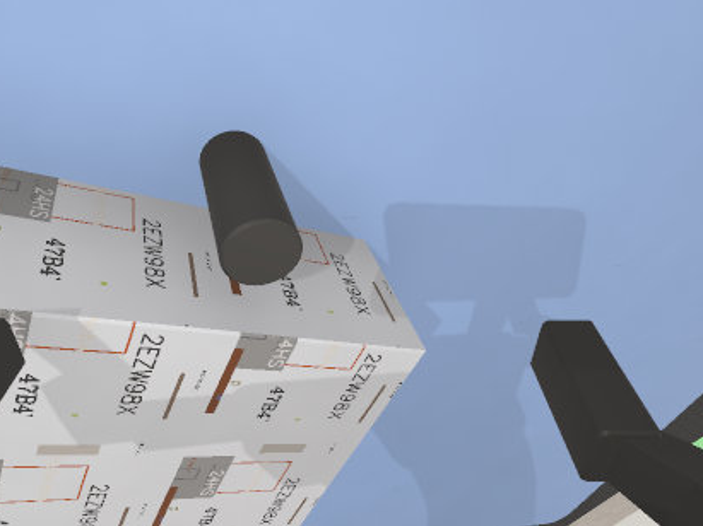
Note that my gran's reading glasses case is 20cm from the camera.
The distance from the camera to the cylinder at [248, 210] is 13.4cm.
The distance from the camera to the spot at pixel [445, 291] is 25.4cm.
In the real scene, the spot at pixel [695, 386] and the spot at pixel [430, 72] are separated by 36.7cm, point to point.
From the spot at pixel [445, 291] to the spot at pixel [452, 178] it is 6.4cm.
